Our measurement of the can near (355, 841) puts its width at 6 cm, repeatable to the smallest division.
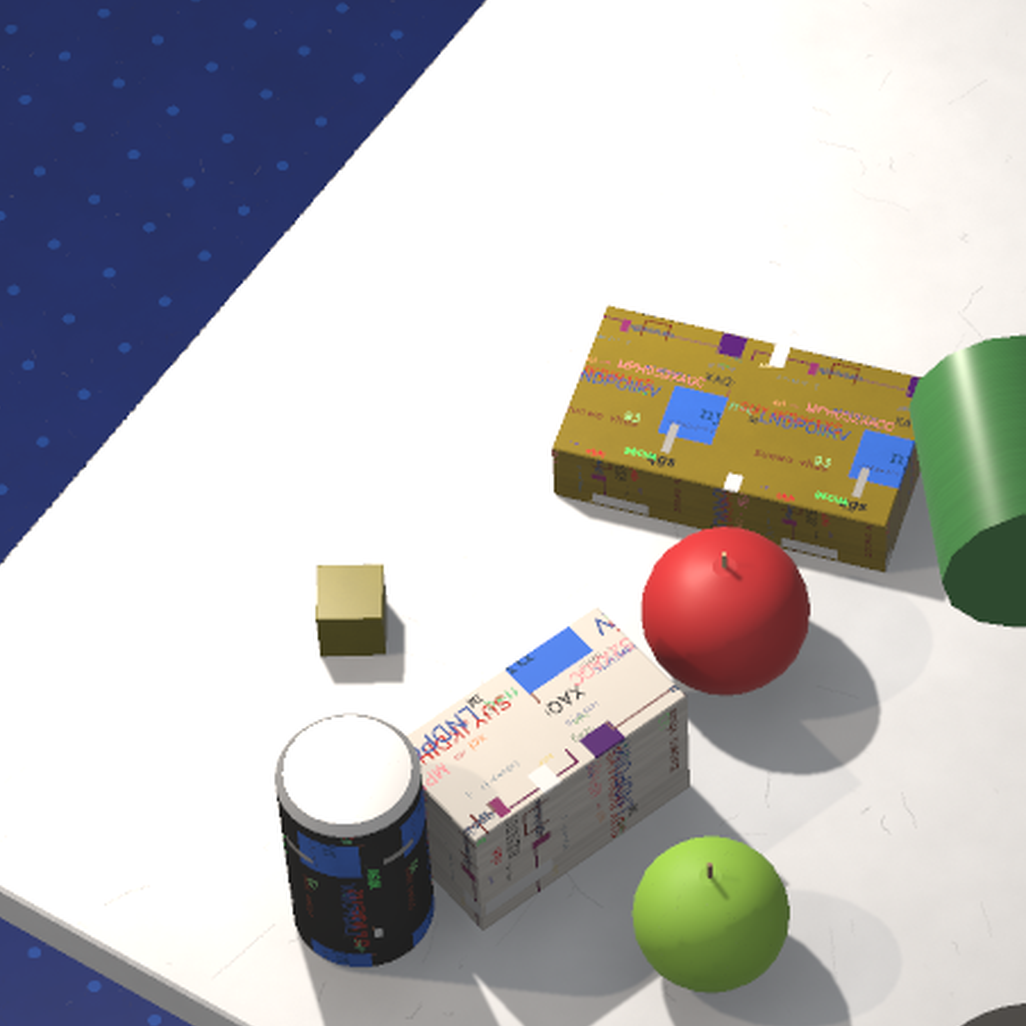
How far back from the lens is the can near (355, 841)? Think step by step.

Actual size ≈ 6.0 cm (from the question)
Edges: (285, 849), (424, 833)
Size in pixels = √((424 − 285)² + (849 − 833)²) = 140 px
Focal length ≈ 5900 px
Distance = focal length × actual size ÷ size in pixels = 5900 × 6.0 ÷ 140 = 252.9 cm
